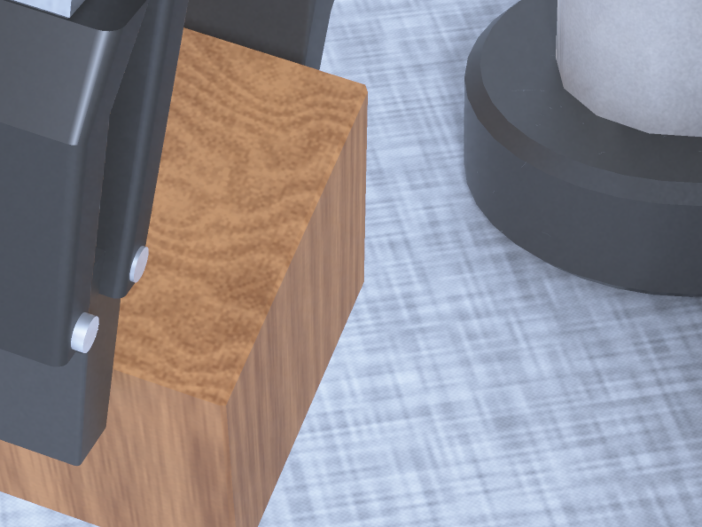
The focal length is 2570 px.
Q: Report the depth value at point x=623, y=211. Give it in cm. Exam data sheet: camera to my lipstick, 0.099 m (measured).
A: ~63.2 cm
